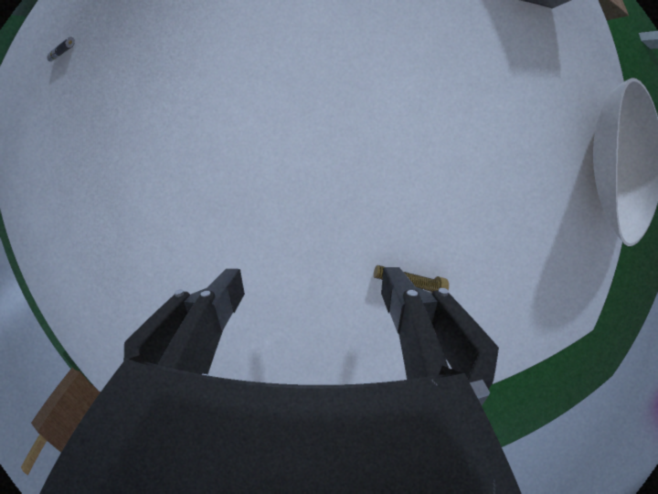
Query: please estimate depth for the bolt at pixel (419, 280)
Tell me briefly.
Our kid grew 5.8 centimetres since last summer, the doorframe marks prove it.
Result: Approximately 16.7 centimetres.
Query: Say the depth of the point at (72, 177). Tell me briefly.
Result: Looks like 14.7 centimetres.
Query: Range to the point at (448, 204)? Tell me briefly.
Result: It's roughly 15.6 centimetres from the lens.
